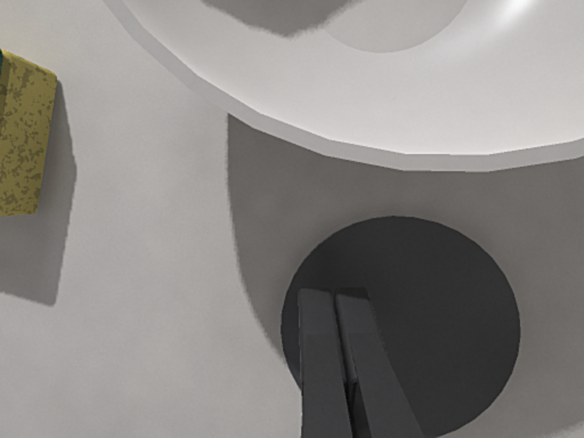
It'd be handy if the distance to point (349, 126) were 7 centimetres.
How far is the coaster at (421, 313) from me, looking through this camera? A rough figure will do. 12 centimetres
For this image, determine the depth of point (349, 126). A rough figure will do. 9 centimetres
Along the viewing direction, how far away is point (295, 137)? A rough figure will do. 6 centimetres
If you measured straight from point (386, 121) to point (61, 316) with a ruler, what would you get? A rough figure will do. 17 centimetres
